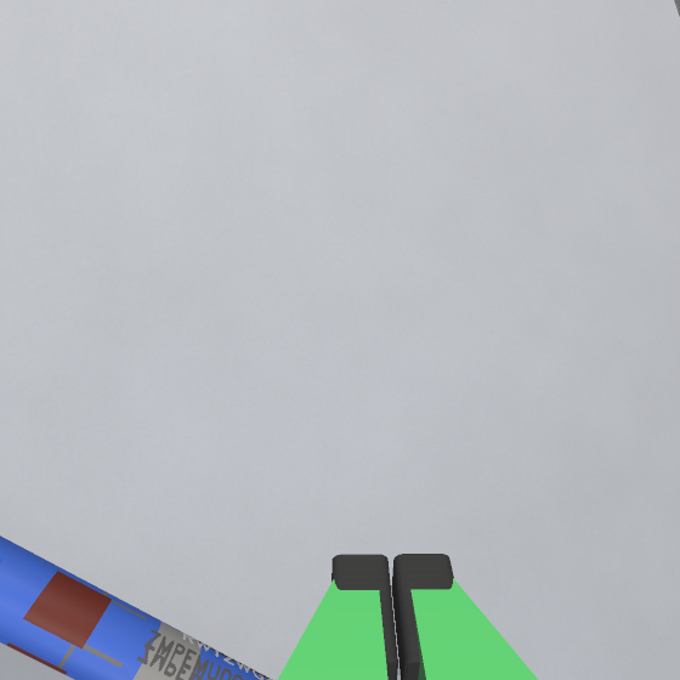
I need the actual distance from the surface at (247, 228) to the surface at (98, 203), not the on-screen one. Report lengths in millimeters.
The distance is about 32 mm.
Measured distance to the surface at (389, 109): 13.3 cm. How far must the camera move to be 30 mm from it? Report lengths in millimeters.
It works out to 103 mm.
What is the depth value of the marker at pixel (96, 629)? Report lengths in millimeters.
96 mm from the camera.
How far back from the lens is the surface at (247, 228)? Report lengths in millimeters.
122 mm.
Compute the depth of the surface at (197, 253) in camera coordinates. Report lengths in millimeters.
119 mm from the camera.
